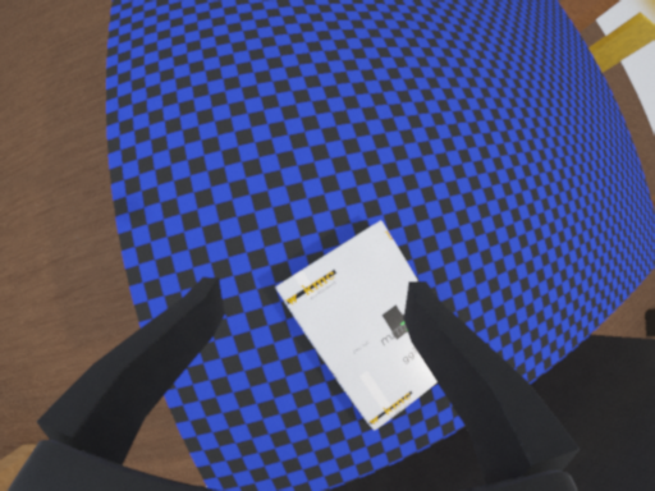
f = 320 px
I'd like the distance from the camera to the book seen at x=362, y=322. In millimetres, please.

I'd say 373 mm.

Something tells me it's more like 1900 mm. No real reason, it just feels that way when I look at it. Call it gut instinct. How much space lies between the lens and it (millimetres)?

It's about 373 mm away.

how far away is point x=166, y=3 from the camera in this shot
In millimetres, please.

Depth: 400 mm.

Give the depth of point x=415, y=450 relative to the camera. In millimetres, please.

It's roughly 393 mm from the lens.

